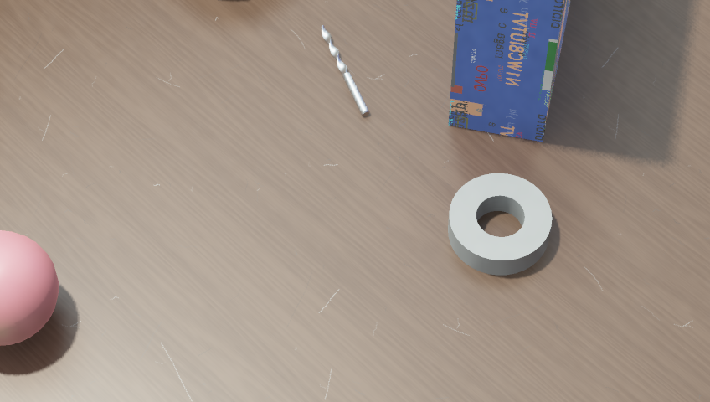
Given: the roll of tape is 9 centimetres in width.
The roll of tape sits 152 centimetres from the camera.
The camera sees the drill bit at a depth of 164 centimetres.
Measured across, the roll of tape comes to 9 centimetres.
